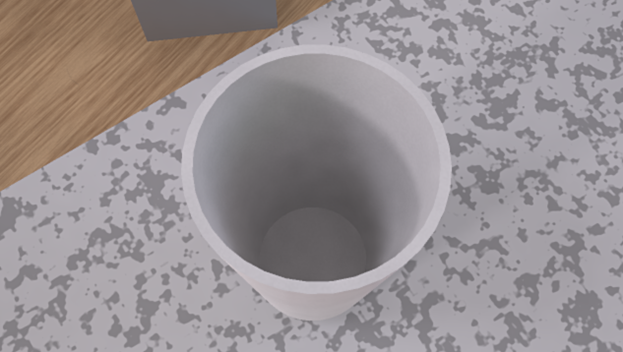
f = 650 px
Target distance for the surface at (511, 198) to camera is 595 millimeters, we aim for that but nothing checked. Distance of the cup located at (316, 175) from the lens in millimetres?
254
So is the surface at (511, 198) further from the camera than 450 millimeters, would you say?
No.
